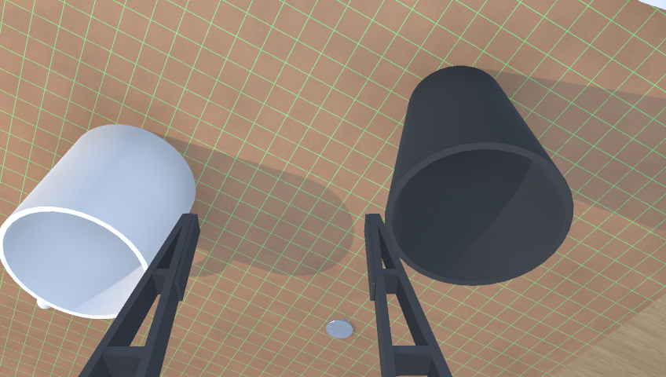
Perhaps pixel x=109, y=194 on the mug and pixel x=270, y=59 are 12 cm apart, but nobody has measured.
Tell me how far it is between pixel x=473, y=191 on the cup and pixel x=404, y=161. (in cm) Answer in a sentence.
A string stretched from pixel x=473, y=191 on the cup to pixel x=404, y=161 would measure 7.6 cm.

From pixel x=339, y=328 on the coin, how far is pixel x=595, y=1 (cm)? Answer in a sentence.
A straight line from pixel x=339, y=328 on the coin to pixel x=595, y=1 would be 27.9 cm long.

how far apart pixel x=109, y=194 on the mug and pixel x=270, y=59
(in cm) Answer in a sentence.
In the real scene, pixel x=109, y=194 on the mug and pixel x=270, y=59 are separated by 11 cm, point to point.

